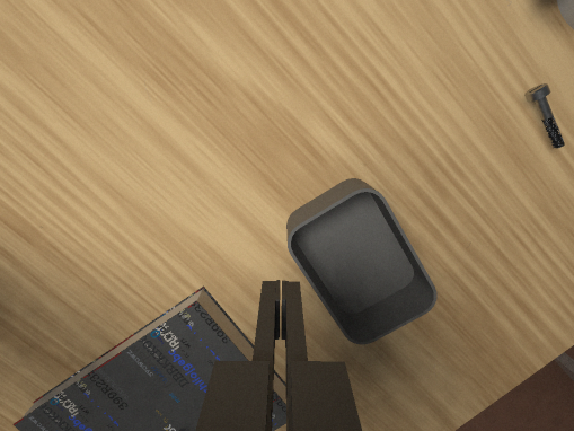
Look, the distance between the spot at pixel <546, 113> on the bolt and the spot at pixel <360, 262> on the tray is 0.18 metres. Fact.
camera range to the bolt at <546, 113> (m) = 0.26
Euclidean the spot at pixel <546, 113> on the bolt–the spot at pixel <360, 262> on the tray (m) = 0.18
